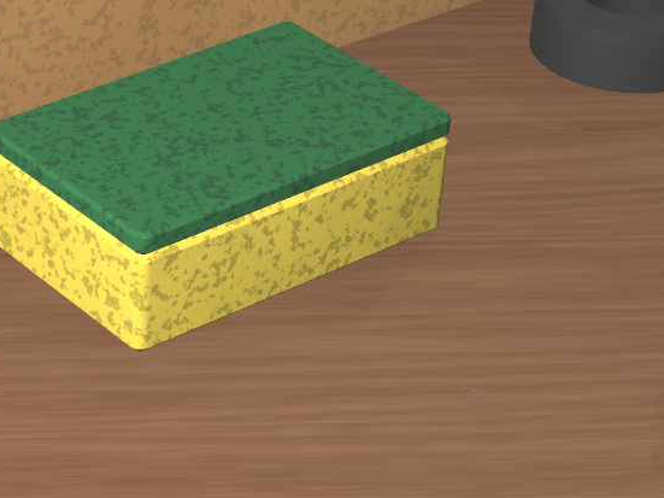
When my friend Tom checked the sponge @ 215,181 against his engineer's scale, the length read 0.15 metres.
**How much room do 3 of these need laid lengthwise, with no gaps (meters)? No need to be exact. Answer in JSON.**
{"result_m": 0.45}

